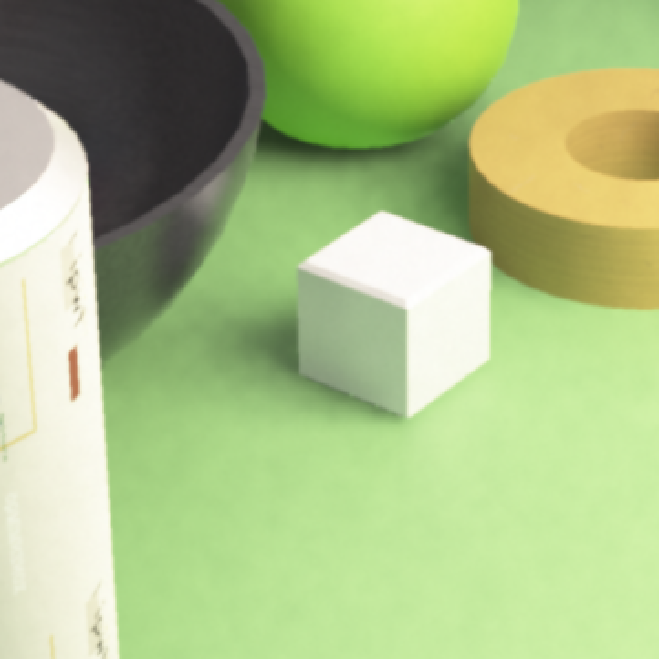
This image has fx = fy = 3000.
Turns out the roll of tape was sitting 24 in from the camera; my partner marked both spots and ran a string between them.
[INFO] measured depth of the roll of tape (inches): 24
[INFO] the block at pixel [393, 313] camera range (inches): 22
